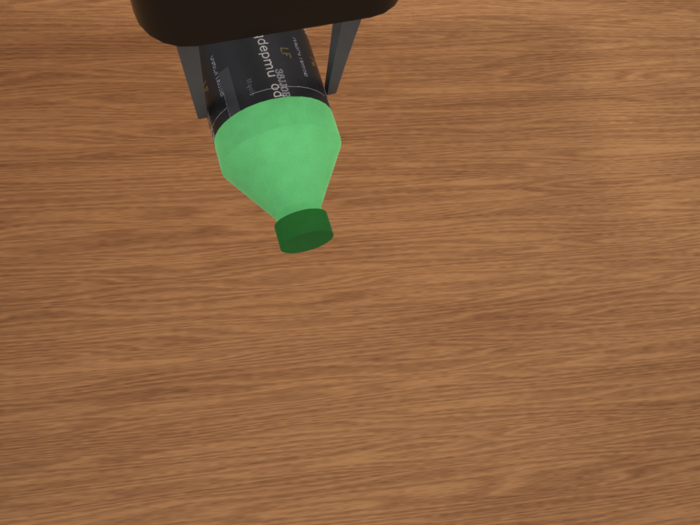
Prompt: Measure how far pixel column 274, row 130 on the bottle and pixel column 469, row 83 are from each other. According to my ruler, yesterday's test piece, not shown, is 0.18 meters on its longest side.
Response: 1.12 meters

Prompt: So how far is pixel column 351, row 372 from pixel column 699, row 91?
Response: 1.003 meters

